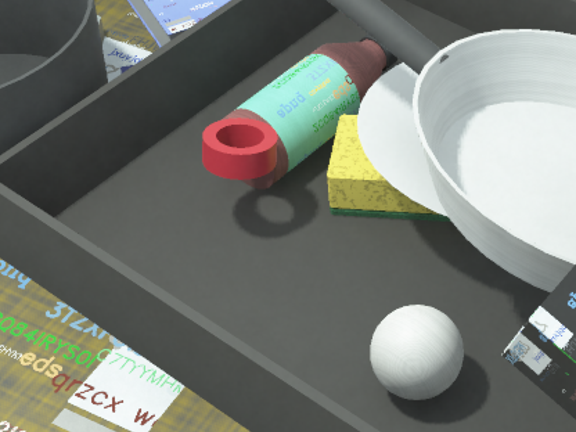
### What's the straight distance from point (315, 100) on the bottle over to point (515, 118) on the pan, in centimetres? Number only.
15.2

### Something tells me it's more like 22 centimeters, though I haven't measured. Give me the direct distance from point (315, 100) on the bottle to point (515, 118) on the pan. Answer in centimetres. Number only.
15.2

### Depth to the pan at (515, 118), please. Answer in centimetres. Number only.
94.2

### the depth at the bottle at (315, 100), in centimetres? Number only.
101.7

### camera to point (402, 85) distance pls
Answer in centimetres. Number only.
101.3

